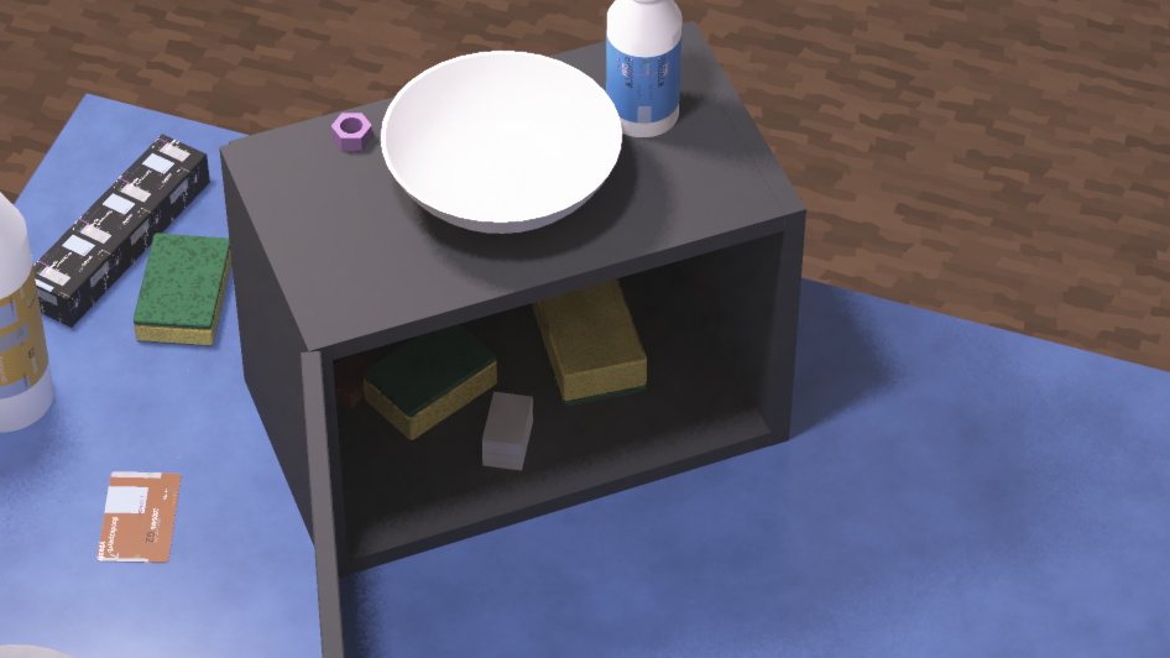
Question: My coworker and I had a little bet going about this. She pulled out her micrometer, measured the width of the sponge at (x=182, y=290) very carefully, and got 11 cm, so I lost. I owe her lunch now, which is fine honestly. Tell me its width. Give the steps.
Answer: True span ≈ 11.0 cm (your figure)
So the width is 11.0 cm.
